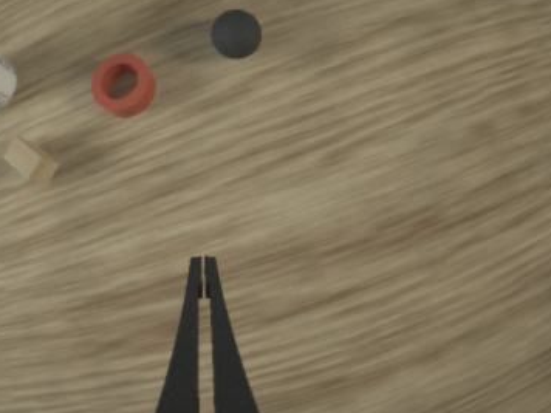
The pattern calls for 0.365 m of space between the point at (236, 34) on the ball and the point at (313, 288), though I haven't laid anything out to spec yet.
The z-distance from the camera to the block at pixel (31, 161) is 0.283 m.
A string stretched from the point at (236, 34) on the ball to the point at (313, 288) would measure 0.192 m.
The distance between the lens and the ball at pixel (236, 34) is 0.282 m.
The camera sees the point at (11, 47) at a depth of 0.327 m.
